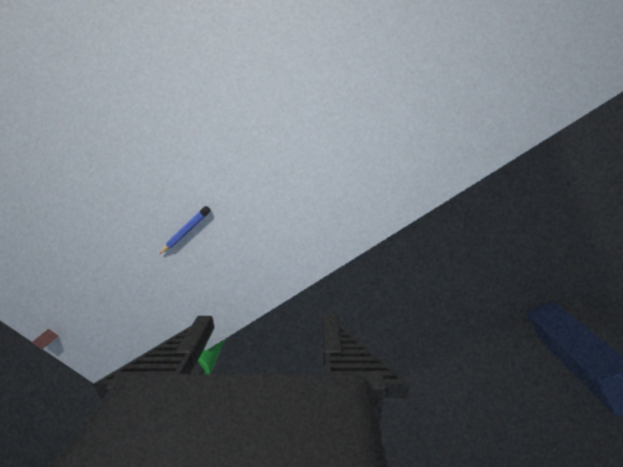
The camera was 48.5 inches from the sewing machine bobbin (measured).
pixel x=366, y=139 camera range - 12.6 inches
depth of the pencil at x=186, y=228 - 14.3 inches
